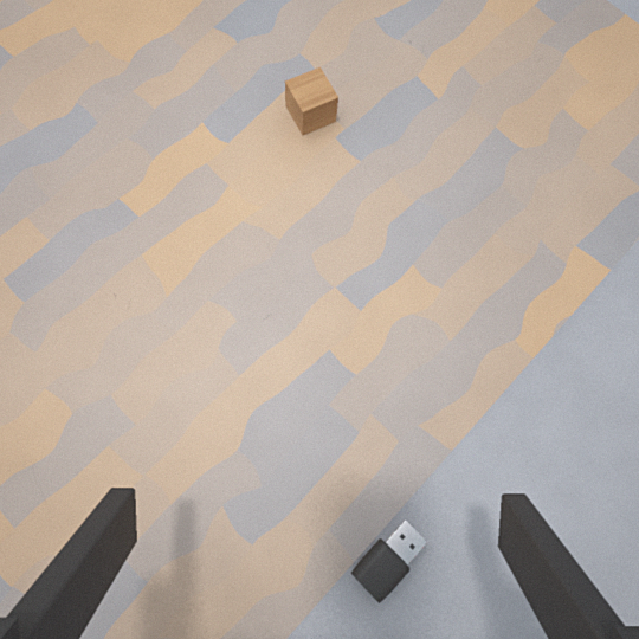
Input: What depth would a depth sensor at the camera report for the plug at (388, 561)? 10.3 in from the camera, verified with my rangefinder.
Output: It's 10.3 in, as stated.
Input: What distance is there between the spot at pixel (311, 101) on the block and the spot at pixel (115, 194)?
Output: It comes to 4.8 in.
